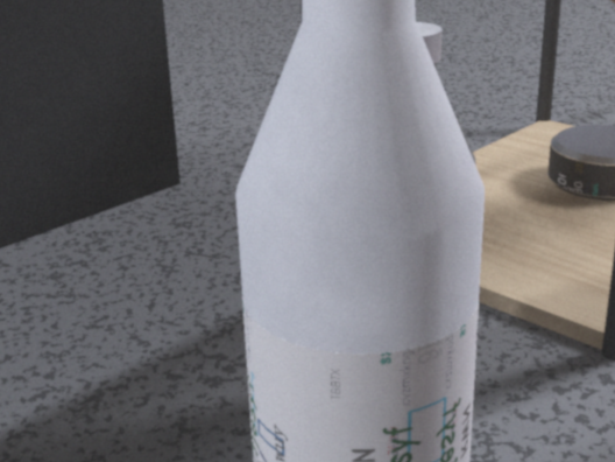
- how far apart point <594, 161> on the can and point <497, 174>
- Close to 0.089 metres.
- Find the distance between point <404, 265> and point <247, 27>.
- The distance is about 1.119 metres.
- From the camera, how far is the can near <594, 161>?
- 0.685 metres from the camera.
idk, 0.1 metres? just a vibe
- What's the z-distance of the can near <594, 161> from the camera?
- Estimated at 0.685 metres.
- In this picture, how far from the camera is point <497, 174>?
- 0.752 metres.
